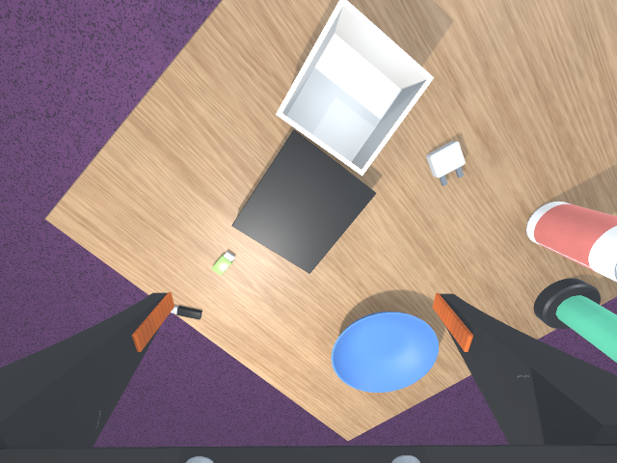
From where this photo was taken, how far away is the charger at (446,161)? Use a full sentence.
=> The distance from the camera to the charger at (446,161) is 319 mm.
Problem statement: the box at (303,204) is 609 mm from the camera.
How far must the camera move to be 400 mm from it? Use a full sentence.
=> That comes to 209 mm.
